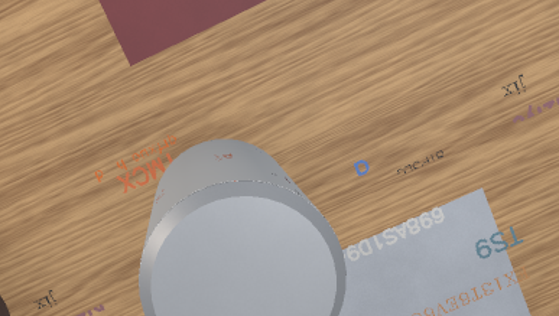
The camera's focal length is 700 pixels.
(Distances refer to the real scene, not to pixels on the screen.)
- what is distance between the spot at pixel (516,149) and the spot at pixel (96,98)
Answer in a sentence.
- Measured point to point, the spot at pixel (516,149) and the spot at pixel (96,98) are 20 cm apart.
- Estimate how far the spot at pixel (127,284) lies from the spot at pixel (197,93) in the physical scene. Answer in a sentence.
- Measured in 3D, the distance from the spot at pixel (197,93) to the spot at pixel (127,284) is 9.9 cm.
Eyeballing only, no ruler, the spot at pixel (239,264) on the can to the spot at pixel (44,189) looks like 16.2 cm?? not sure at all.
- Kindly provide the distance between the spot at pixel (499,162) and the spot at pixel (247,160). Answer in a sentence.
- Taking depth into account, the spot at pixel (499,162) and the spot at pixel (247,160) are 14.6 cm apart.
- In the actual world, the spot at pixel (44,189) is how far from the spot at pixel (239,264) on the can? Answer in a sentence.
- From the spot at pixel (239,264) on the can to the spot at pixel (44,189) it is 14.8 cm.
